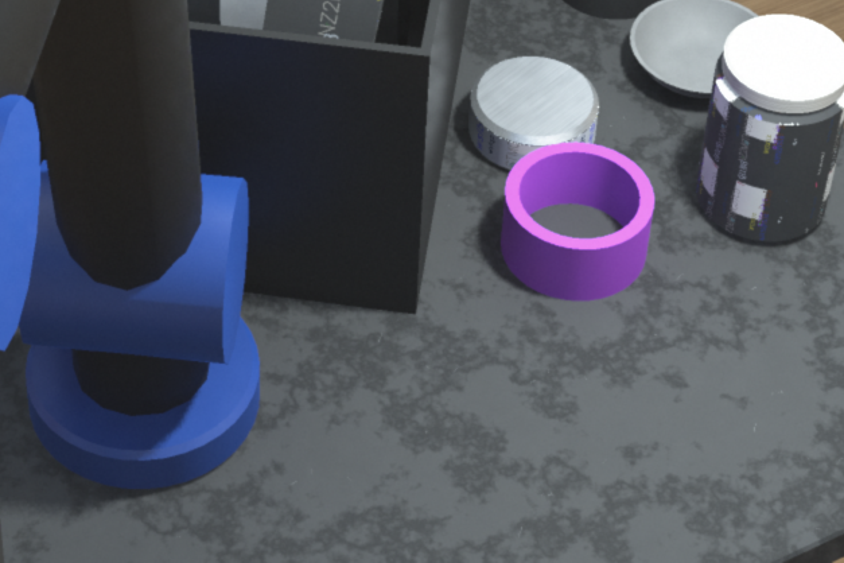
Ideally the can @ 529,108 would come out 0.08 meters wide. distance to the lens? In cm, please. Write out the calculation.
Physical size ≈ 8.8 cm
Endpoints: (469, 128), (593, 87)
Size in pixels = √((593 - 469)² + (128 - 87)²) = 131 px
Focal length ≈ 2400 px
Depth = focal length × physical size / size in pixels = 2400 × 8.8 / 131 = 161.2 cm
